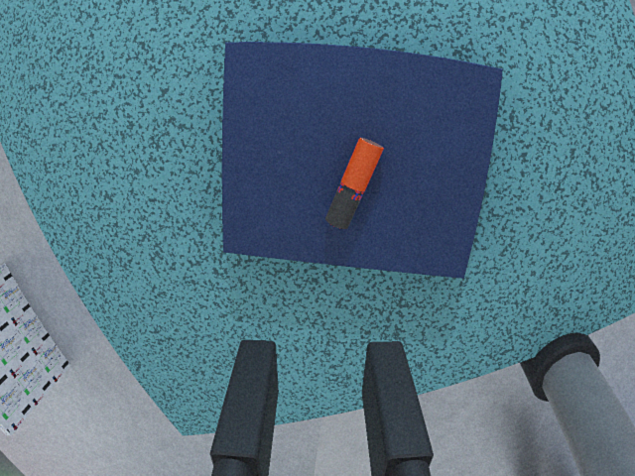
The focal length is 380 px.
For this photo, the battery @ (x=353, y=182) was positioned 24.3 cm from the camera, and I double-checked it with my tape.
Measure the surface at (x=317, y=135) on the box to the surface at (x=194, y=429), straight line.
39.6 cm
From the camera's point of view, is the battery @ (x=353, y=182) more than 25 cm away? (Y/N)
N
